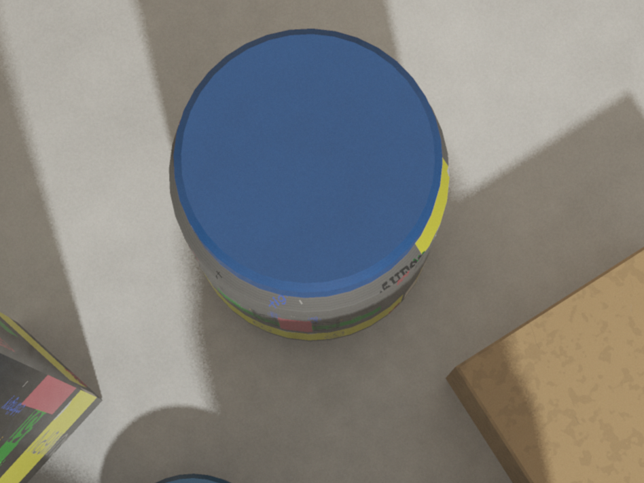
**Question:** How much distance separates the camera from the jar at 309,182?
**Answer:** Depth: 422 millimetres.

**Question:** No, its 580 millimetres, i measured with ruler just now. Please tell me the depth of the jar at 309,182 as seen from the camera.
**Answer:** The depth is 580 millimetres.

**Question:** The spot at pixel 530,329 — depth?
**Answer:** The depth is 654 millimetres.

